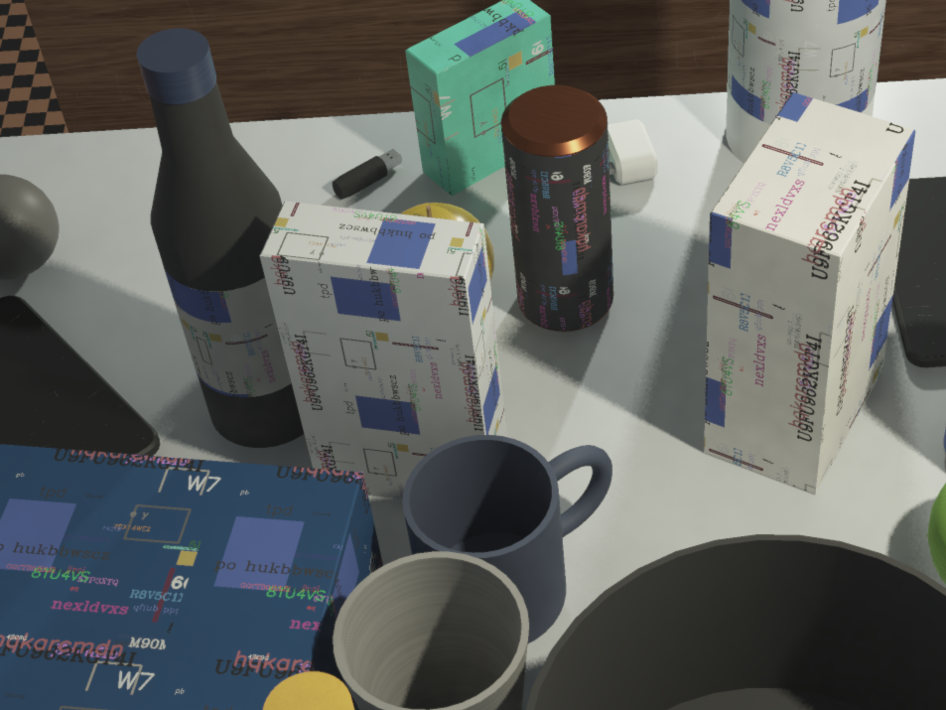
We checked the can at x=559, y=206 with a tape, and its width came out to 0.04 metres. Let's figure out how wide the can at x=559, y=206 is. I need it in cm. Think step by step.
Real span: about 4.0 cm (your figure)
So the width is 4.0 cm.
